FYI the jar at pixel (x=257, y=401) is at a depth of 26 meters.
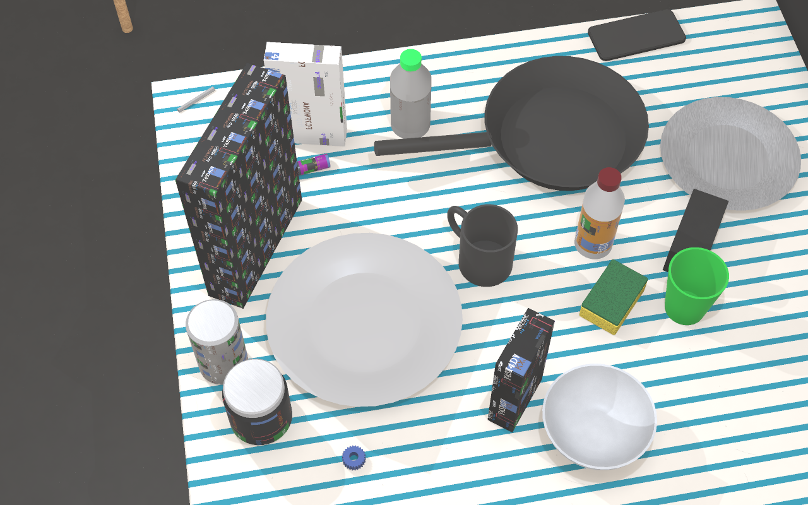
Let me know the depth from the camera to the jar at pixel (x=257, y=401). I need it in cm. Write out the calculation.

26 meters can't be right, so I'll go by the picture.
Physical size ~ 8.0 cm
Opposite edges: (225, 408), (288, 395)
Apparent size = sqrt((288 - 225)**2 + (408 - 395)**2) = 64 px
Focal length ~ 1220 px
Depth = focal length * physical size / apparent size = 1220 * 8.0 / 64 = 152.5 cm
